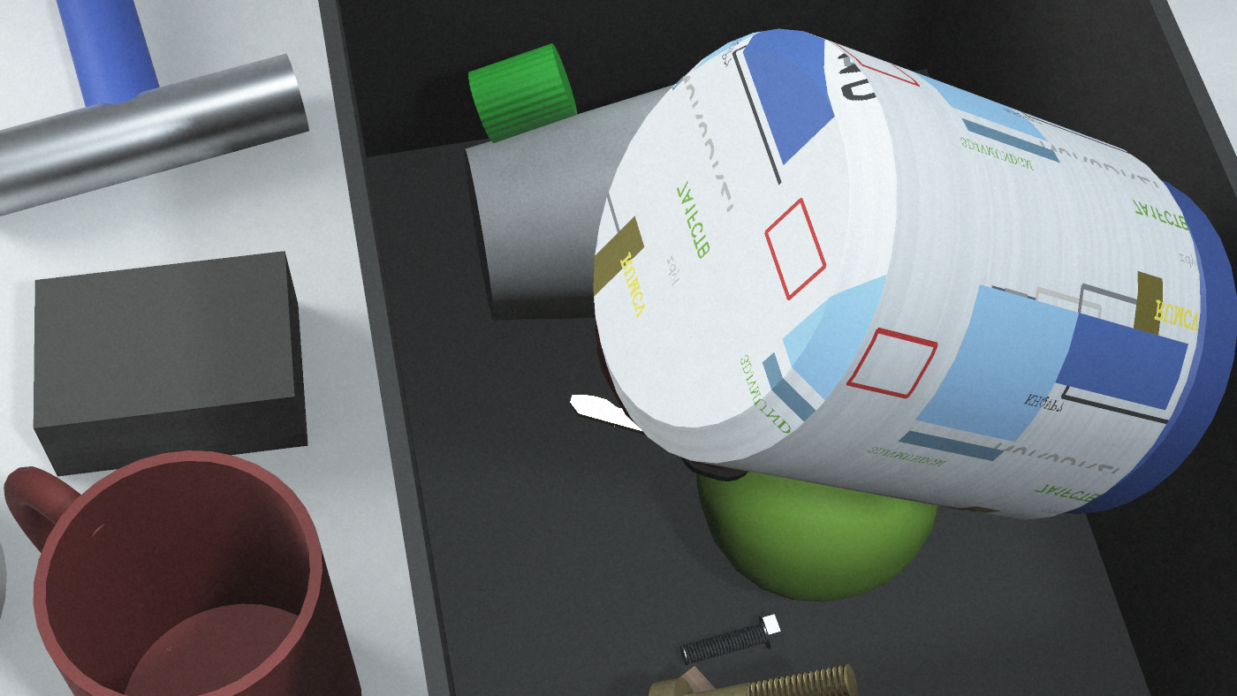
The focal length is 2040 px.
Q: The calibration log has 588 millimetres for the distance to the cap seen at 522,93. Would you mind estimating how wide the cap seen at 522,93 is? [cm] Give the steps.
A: Distance = 58.8 cm (given)
Opposite edges: (477, 108), (567, 78)
Size in pixels = √((567 − 477)² + (108 − 78)²) = 95 px
Actual size = distance × size in pixels / focal length = 58.8 × 95 / 2040 = 2.7 cm
